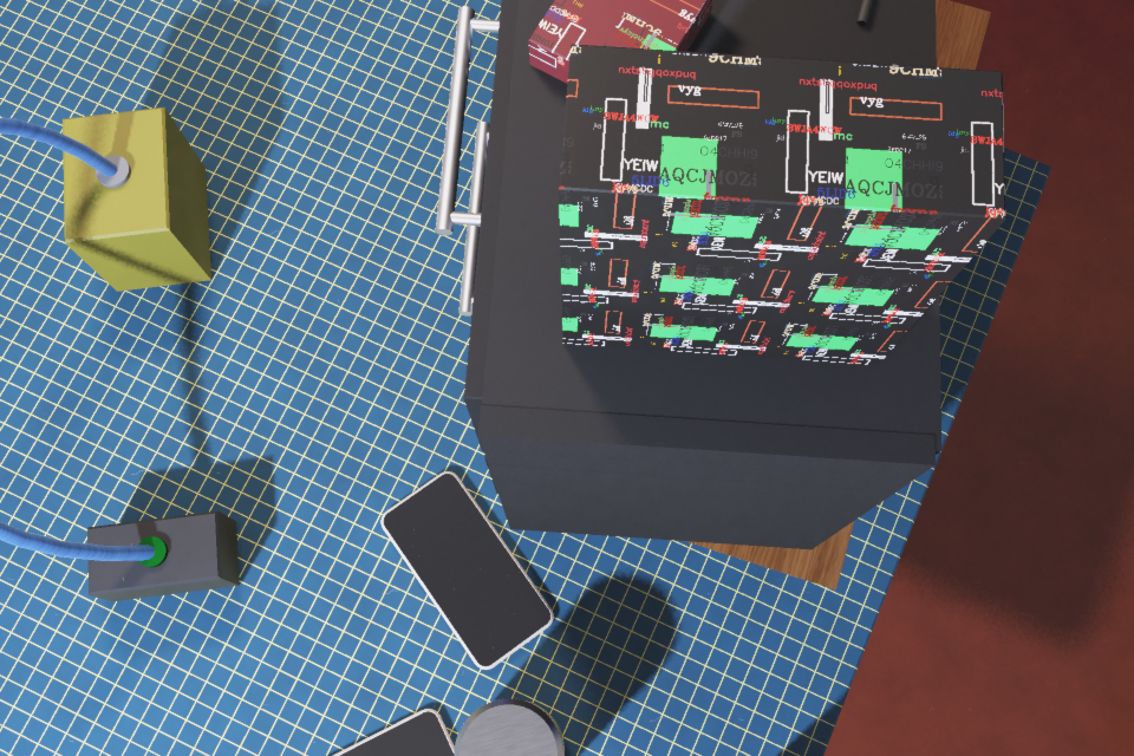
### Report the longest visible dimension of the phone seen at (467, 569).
around 14.7 cm

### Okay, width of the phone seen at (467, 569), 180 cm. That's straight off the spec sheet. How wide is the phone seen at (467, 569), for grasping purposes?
I think there's been a mix-up: it looks like 7 cm, not 180 cm.

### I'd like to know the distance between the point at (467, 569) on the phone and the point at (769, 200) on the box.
around 55.9 cm

